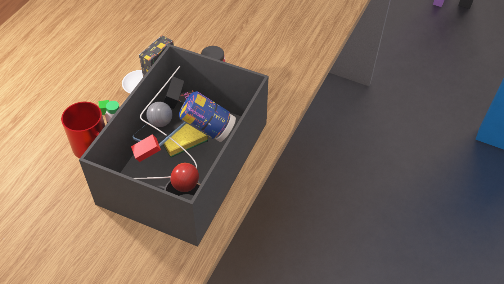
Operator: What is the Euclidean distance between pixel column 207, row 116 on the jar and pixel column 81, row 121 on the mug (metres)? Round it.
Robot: 0.3 m
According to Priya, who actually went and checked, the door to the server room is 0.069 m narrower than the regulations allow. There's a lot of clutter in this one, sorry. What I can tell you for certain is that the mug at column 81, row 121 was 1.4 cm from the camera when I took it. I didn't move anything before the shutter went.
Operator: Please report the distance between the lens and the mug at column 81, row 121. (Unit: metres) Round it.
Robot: About 1.4 m, going by the photo. Is 1.4 cm a typo?
